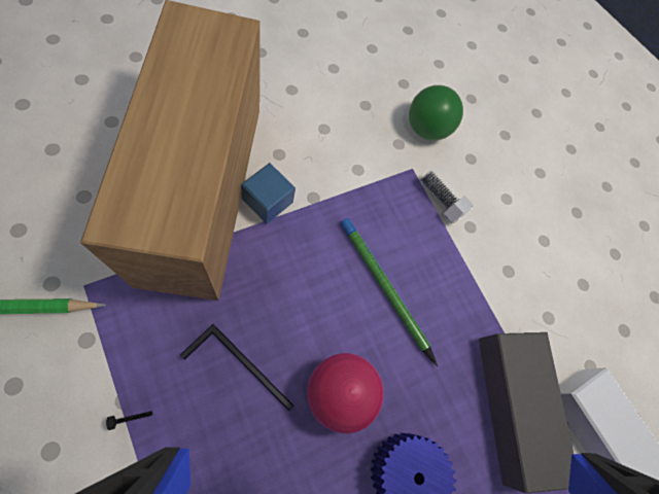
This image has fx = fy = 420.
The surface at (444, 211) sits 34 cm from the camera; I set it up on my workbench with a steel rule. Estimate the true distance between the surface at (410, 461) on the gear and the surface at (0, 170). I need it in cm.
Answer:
approx. 33.5 cm
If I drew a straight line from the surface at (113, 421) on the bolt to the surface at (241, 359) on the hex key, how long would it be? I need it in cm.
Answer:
approx. 8.1 cm
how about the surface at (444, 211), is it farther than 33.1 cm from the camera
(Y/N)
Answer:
Y
